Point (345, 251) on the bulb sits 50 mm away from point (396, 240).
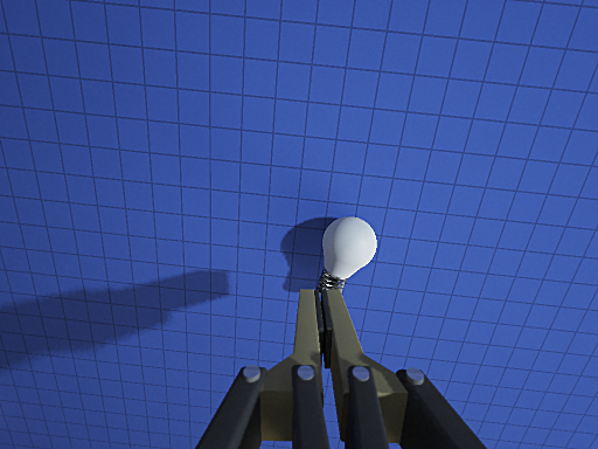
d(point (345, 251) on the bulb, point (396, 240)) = 50 mm.
